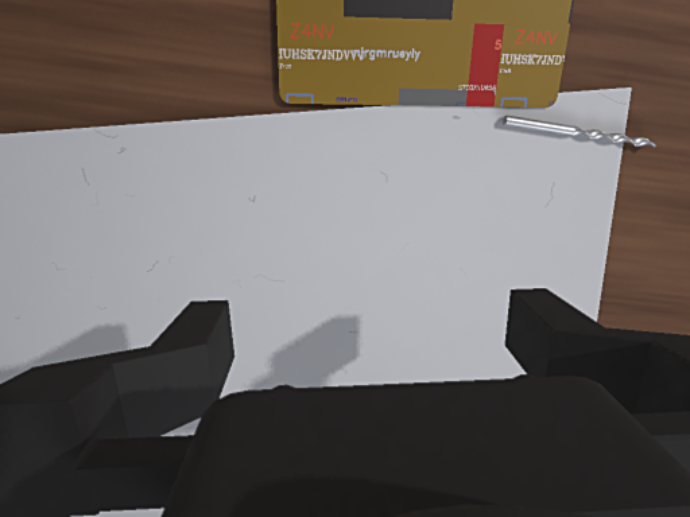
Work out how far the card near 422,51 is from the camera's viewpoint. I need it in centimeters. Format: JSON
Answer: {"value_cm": 13}
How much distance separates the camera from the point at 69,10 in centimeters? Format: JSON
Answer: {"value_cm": 12.4}
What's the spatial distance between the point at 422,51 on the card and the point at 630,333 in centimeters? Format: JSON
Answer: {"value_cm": 9.4}
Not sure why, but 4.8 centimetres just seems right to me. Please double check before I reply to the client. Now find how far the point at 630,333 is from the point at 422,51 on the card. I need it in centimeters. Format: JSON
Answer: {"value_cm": 9.4}
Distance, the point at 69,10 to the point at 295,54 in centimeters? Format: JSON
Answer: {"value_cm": 6.4}
